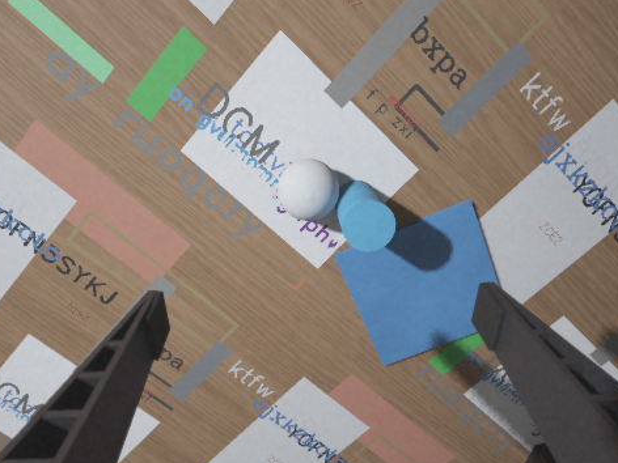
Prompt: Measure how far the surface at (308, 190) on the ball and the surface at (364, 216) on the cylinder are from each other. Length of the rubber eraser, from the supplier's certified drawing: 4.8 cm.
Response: ~3.8 cm

